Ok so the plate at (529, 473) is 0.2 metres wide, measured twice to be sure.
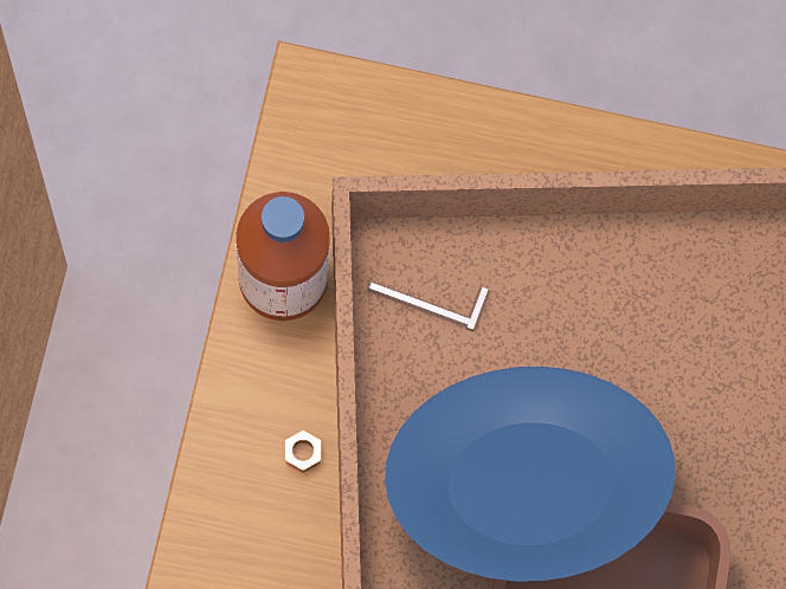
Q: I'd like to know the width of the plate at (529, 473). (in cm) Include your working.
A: Real size = 20.0 cm (from the question)
There's nothing to calculate: the width is 20.0 cm.
